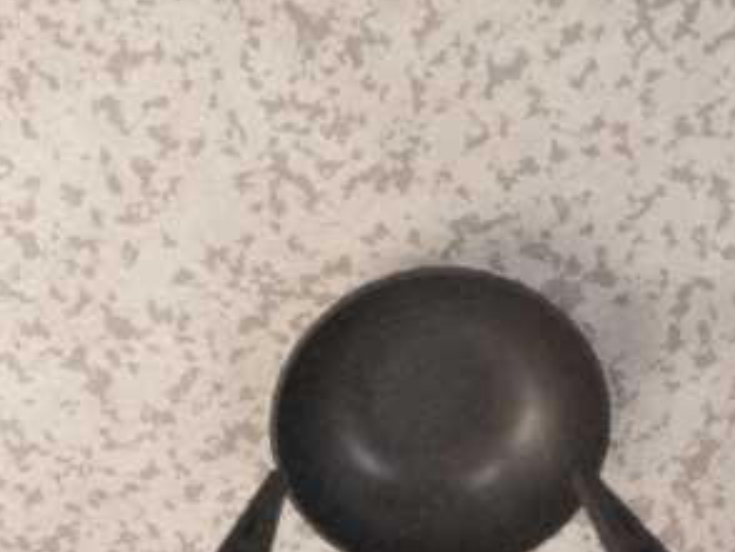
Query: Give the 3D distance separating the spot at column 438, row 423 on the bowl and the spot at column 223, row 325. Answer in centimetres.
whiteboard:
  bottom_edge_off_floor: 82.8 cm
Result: 12.1
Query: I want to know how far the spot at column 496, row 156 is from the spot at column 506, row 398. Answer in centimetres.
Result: 12.3
